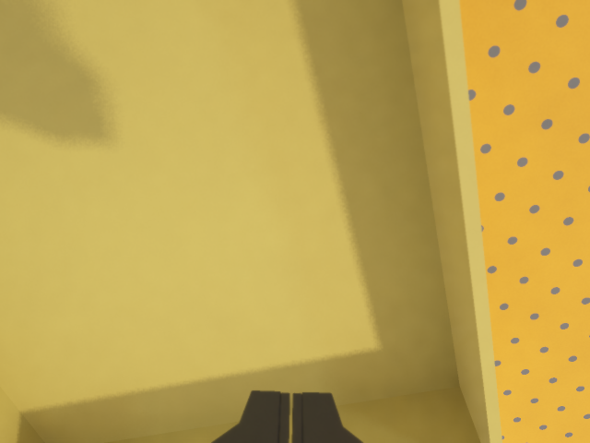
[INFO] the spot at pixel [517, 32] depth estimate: 15.3 cm
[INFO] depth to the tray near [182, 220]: 18.5 cm
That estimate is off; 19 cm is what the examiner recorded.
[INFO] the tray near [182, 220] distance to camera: 19 cm
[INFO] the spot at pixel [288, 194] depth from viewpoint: 18.4 cm
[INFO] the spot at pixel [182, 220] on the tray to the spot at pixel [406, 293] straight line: 10.1 cm
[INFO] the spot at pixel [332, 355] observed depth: 22.5 cm
